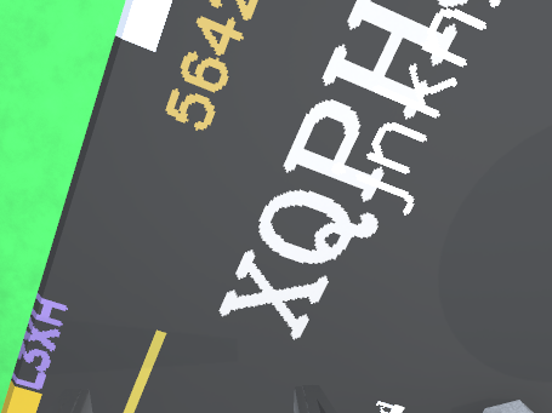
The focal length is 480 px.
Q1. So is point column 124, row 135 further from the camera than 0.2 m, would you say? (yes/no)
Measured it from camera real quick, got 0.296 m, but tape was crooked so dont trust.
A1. no

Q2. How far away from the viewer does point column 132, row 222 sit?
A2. 0.124 m

